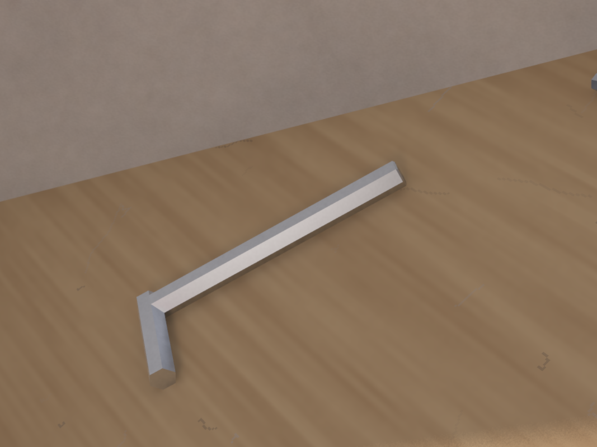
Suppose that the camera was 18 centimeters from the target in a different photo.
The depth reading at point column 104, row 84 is 41 centimeters.
